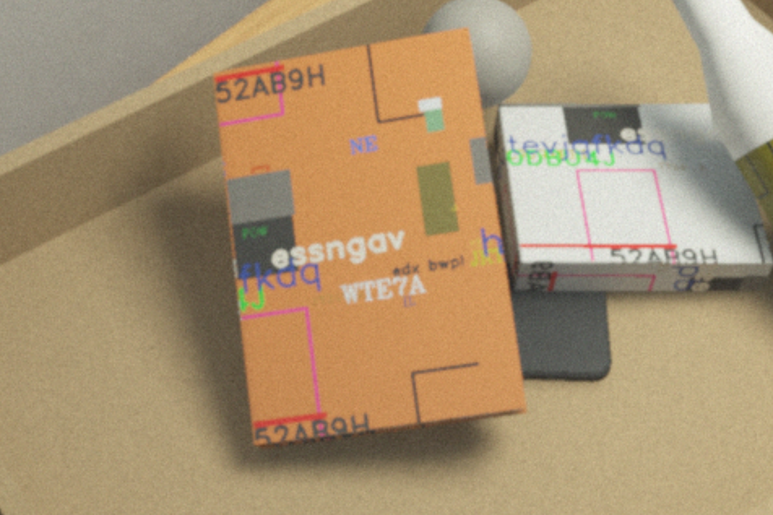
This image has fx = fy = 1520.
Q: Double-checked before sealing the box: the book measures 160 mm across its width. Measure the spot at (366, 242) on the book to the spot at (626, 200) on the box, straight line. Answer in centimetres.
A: 19 cm
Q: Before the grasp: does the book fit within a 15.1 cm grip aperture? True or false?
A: False
